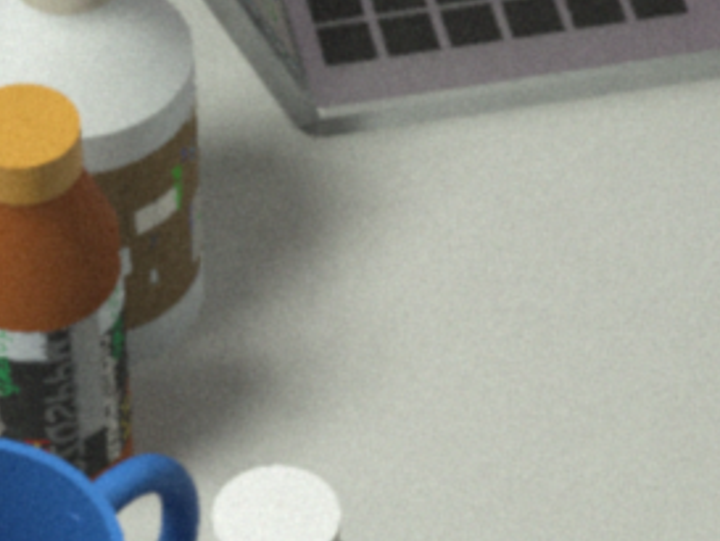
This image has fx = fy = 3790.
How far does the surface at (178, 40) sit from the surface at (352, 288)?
10.9 cm
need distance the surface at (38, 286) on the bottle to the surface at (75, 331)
2 cm
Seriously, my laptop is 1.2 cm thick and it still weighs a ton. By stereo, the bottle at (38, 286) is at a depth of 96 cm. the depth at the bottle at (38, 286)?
96 cm
